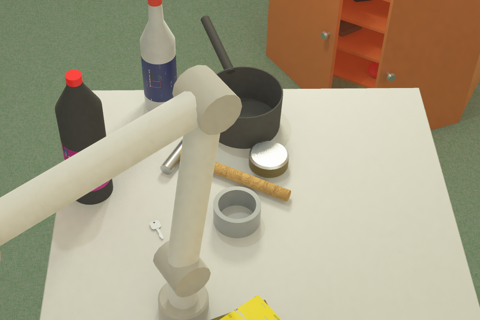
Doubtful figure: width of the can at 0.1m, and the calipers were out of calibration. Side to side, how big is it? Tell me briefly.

Approximately 0.08m.

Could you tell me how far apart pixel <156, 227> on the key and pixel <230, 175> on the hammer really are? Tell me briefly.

0.2m or so.

